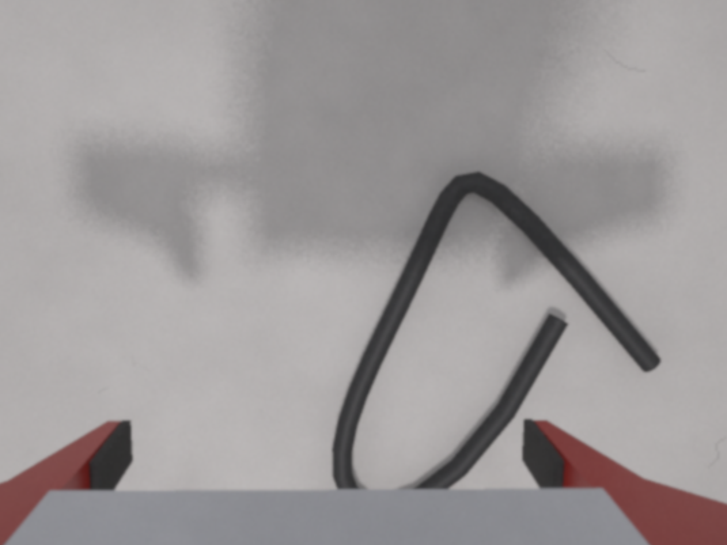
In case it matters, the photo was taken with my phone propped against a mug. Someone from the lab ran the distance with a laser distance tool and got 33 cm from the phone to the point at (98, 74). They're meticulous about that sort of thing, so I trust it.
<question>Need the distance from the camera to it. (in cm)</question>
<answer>33 cm</answer>
